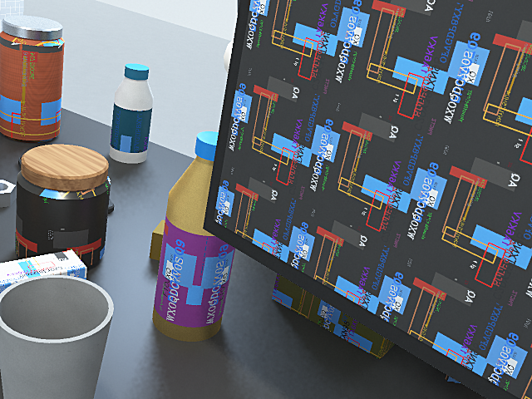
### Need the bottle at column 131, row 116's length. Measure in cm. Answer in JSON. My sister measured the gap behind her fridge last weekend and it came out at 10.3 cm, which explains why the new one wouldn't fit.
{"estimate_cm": 12.7}

